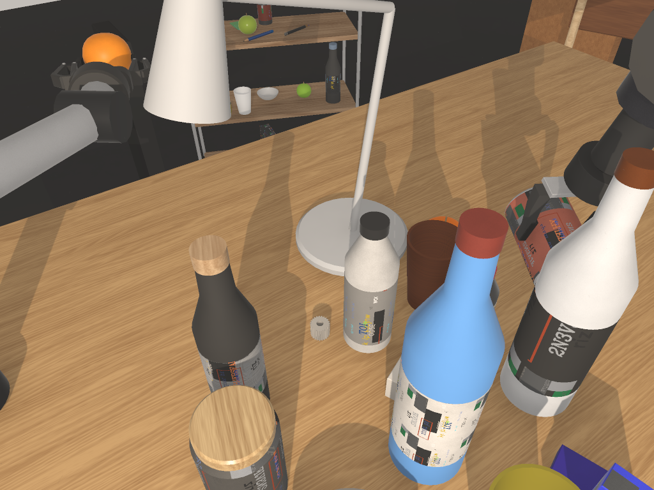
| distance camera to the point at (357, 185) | 27.7 inches |
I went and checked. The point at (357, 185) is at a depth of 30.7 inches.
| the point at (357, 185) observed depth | 30.7 inches |
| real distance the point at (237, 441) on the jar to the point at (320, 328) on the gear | 10.1 inches |
